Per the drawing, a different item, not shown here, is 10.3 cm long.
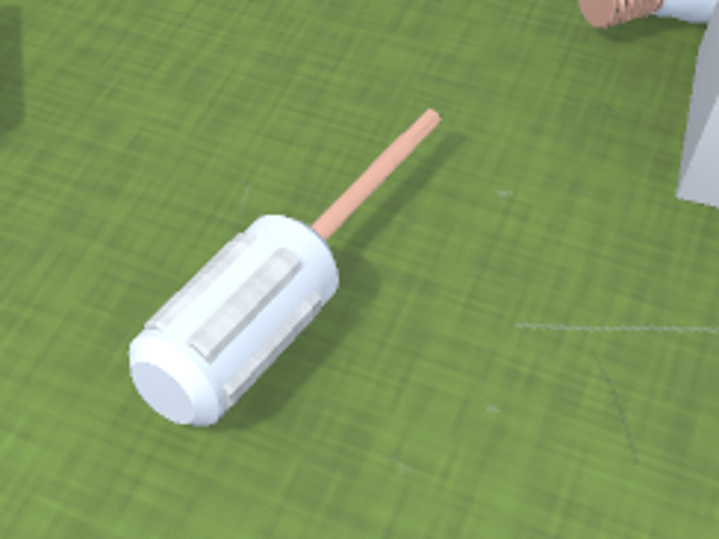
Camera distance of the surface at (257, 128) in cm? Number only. 27.8
